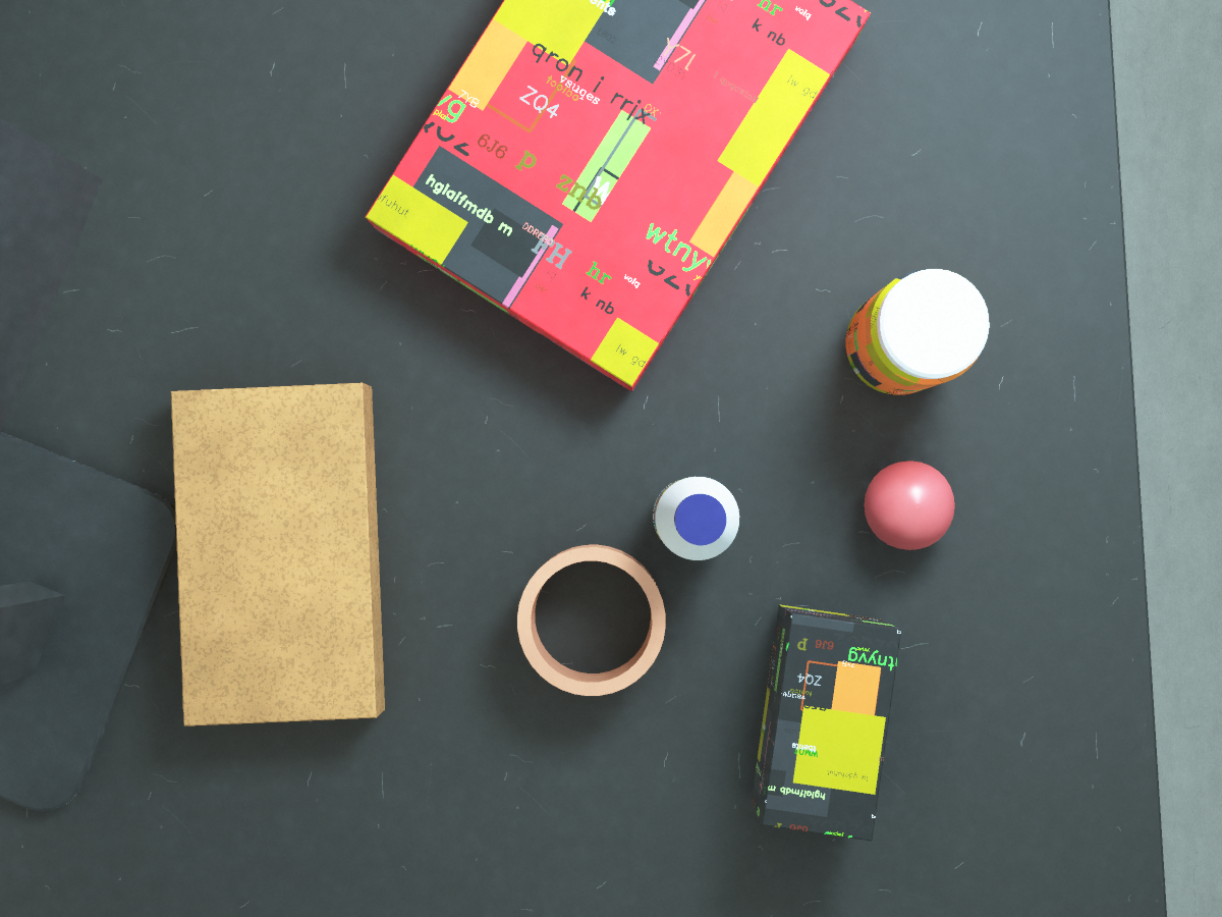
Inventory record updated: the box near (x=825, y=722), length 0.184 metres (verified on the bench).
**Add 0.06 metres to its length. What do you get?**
0.244 metres.

